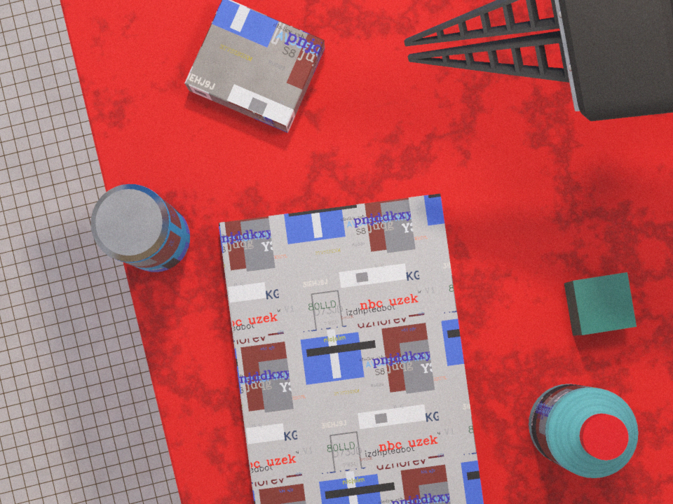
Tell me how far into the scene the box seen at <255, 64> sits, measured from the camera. 101.9 cm
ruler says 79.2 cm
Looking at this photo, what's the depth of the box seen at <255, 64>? 79.2 cm
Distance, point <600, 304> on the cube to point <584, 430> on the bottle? 10.7 cm
